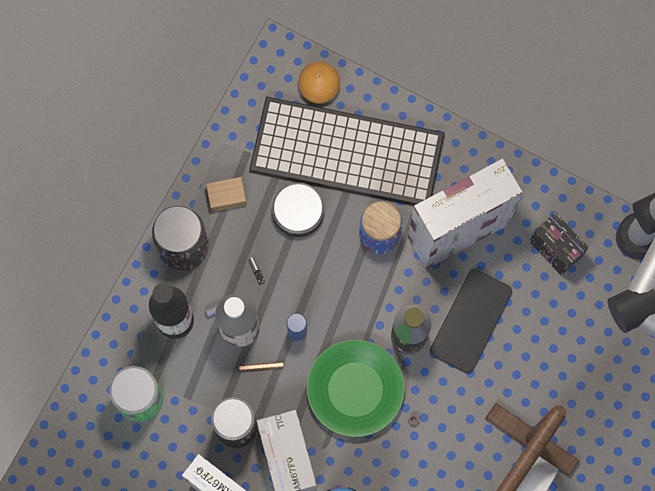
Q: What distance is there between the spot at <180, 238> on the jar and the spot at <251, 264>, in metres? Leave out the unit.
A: 0.16
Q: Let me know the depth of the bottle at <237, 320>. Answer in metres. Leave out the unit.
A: 2.68
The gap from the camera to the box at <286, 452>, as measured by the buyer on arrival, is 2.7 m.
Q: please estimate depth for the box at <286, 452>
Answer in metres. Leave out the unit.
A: 2.7
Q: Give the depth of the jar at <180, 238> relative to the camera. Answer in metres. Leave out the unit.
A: 2.73
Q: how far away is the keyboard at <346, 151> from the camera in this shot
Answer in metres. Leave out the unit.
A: 2.86
